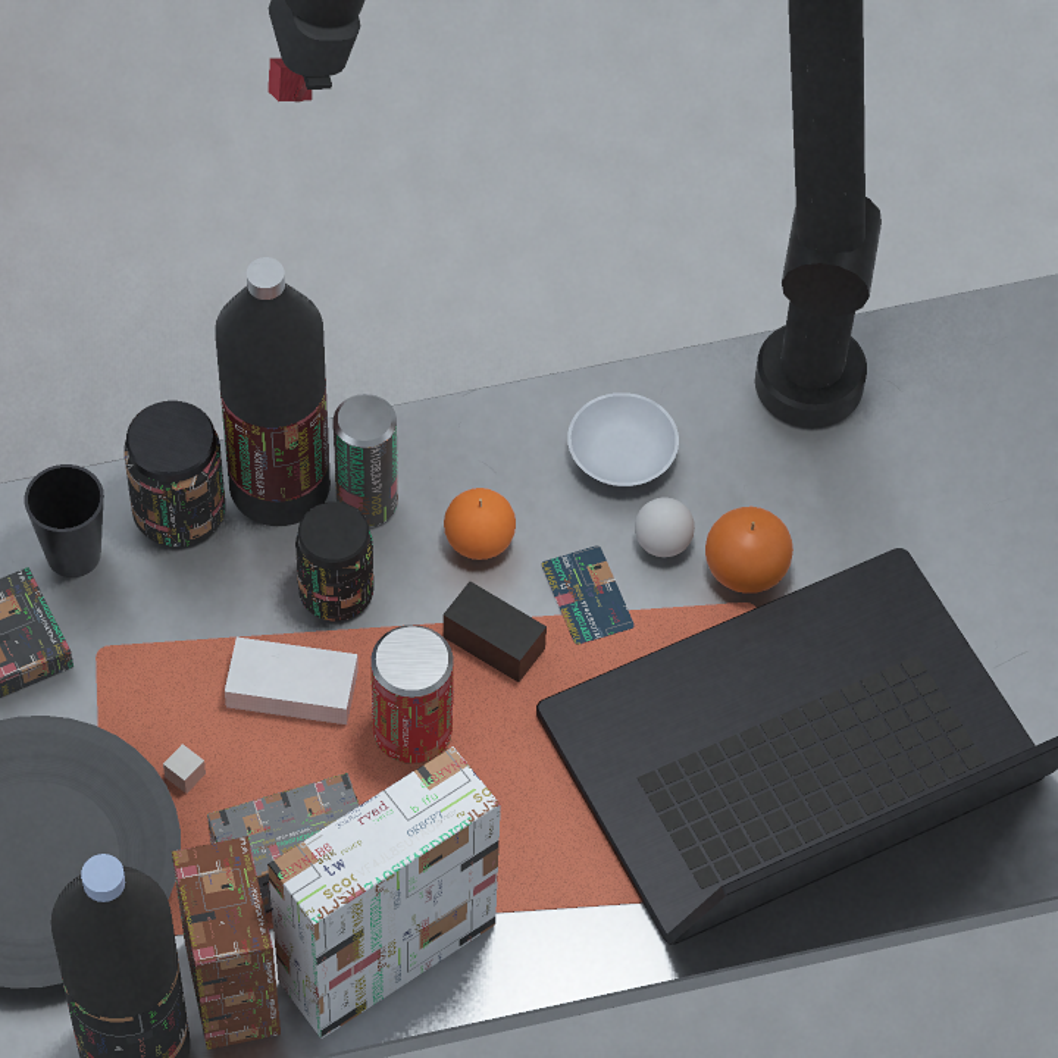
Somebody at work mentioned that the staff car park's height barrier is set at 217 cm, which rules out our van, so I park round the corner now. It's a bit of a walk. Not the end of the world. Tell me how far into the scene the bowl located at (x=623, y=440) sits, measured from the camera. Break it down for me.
True size: about 9.5 cm
Edges: (567, 439), (678, 439)
Size in the image = 678 - 567 = 111 px
Focal length: about 3390 px
Distance = focal length * true size / size in the image = 3390 * 9.5 / 111 = 290.1 cm
